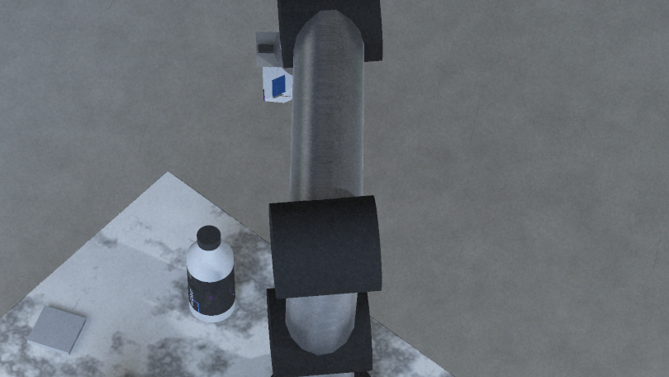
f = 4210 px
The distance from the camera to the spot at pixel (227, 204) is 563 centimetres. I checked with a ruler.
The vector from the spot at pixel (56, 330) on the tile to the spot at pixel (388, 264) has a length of 92 centimetres.
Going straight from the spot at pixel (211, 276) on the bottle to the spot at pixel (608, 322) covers 97 centimetres.
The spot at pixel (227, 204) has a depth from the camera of 563 centimetres.
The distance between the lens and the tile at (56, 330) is 474 centimetres.
